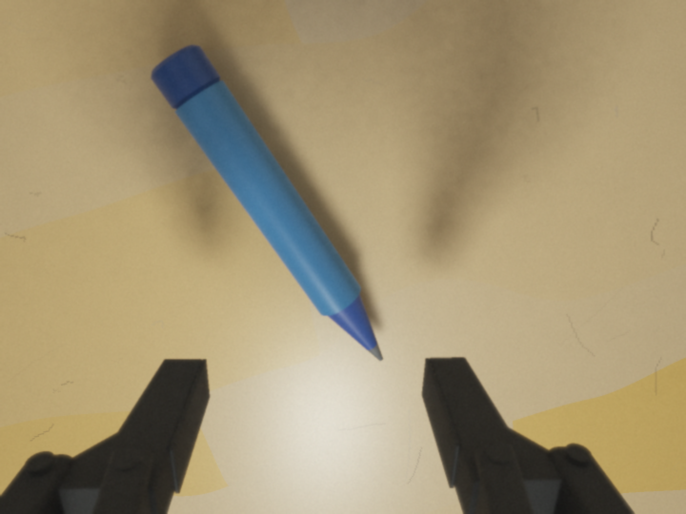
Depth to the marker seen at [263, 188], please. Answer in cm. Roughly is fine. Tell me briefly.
Estimated at 12 cm.
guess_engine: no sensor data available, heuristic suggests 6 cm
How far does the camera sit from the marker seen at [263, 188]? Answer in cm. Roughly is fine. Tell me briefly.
The depth is 12 cm.
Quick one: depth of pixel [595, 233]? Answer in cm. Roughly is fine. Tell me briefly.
I'd estimate 14 cm.
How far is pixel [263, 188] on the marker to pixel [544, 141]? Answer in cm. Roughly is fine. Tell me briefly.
That's roughly 8 cm.
